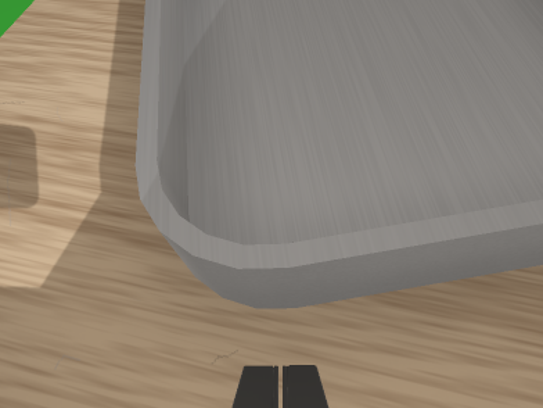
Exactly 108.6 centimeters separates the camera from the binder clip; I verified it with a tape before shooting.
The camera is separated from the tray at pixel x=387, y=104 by 19 centimeters.
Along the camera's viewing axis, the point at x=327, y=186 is 17 centimeters out.
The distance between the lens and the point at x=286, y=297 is 13.7 centimeters.
